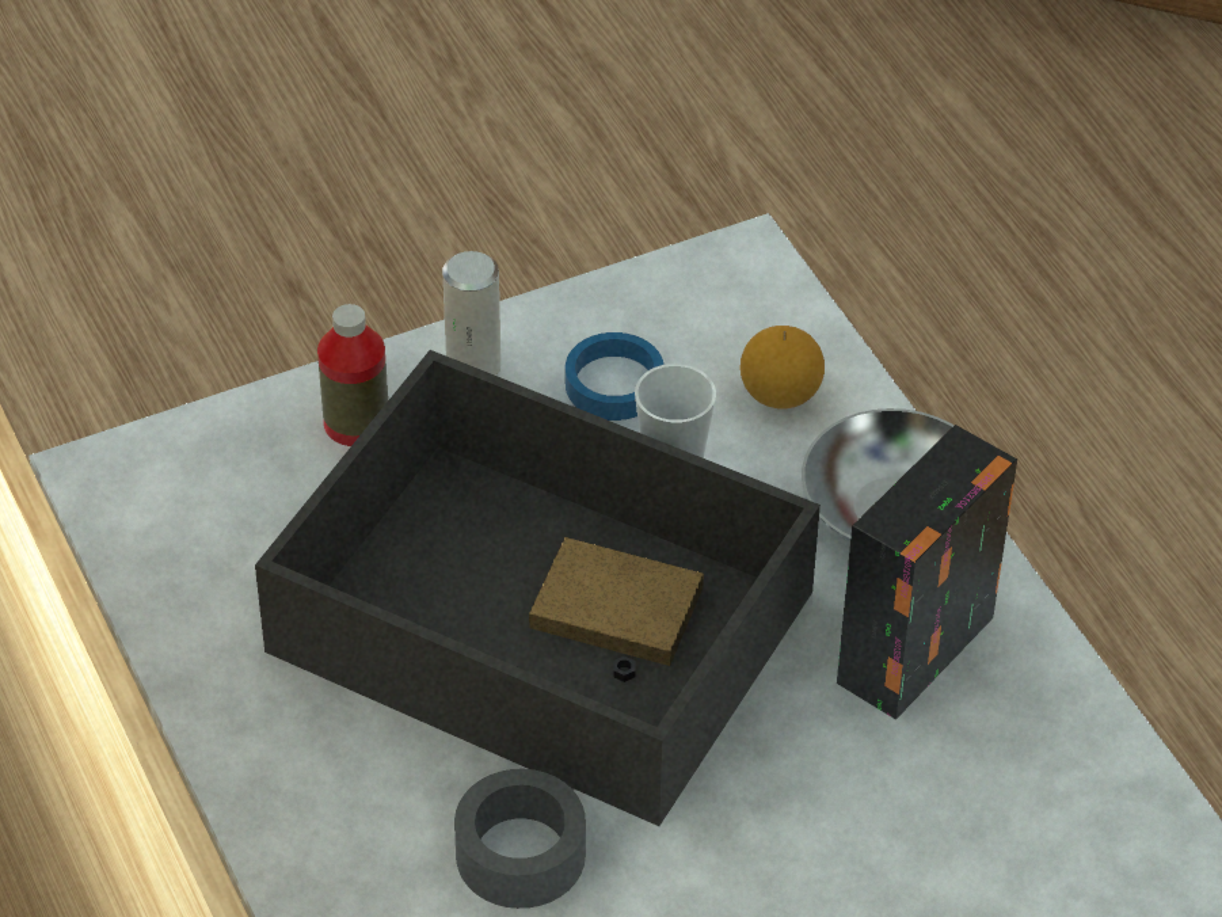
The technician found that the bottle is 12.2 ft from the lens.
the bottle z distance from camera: 12.2 ft
